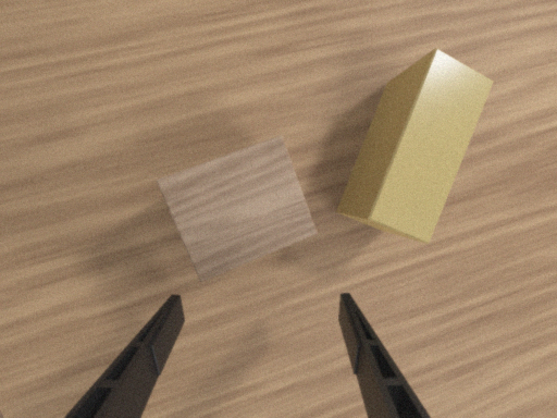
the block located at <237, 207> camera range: 9 cm
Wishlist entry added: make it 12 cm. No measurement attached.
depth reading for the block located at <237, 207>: 9 cm
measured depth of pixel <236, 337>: 15 cm
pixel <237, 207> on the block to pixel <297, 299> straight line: 8 cm
